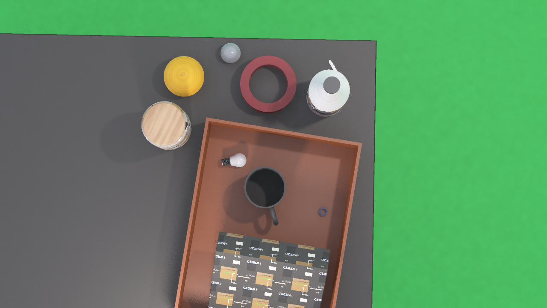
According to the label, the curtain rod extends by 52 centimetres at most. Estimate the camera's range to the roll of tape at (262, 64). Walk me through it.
Real size ~ 10.9 cm
Opposite edges: (240, 84), (296, 84)
Size in pixels = 296 - 240 = 56 px
Focal length ~ 1420 px
Depth = focal length * real size / size in pixels = 1420 * 10.9 / 56 = 276.4 cm
